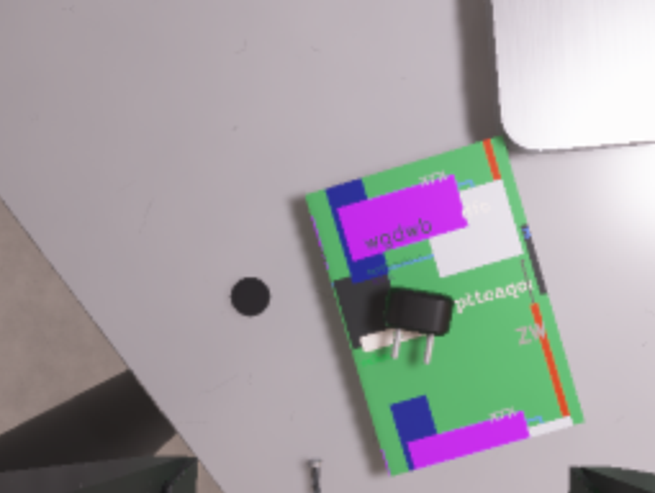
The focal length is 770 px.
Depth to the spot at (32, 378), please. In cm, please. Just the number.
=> 129.4
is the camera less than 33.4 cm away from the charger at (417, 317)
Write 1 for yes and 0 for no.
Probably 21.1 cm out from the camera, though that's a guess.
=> 0
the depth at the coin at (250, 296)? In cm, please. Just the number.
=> 48.7
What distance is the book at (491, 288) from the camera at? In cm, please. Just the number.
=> 45.6
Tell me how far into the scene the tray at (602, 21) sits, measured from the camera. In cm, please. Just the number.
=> 46.3
